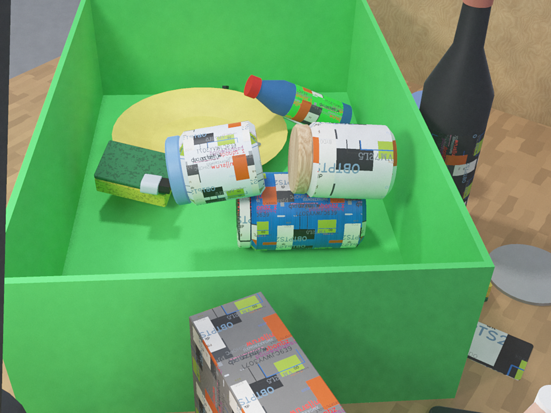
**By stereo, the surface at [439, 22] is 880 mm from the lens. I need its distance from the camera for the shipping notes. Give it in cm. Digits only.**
88

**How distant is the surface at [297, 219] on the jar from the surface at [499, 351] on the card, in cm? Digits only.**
20.3

